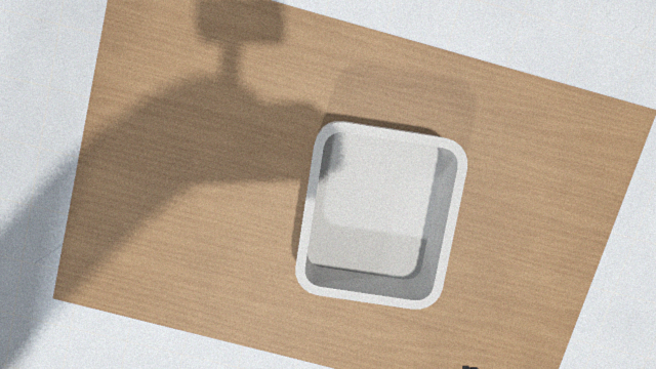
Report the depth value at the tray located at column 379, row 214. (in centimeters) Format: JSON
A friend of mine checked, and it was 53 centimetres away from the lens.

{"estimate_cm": 53}

